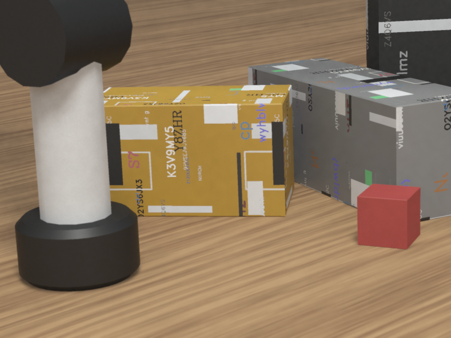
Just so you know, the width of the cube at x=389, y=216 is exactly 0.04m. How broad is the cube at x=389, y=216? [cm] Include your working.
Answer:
Real span ~ 4.0 cm (as stated)
So the width is 4.0 cm.
